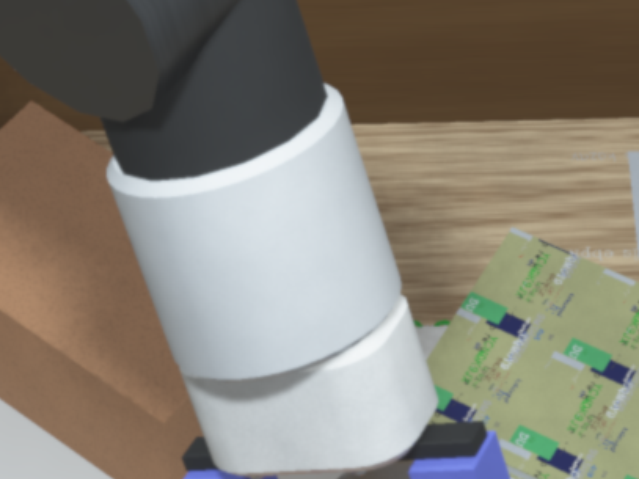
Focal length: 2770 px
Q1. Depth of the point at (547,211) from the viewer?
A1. About 1345mm.

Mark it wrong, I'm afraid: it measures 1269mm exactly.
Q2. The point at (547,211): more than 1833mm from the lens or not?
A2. No.

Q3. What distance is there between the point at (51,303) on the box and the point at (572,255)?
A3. About 245mm.

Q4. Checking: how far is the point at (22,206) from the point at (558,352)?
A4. About 241mm.

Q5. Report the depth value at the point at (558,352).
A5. About 1211mm.

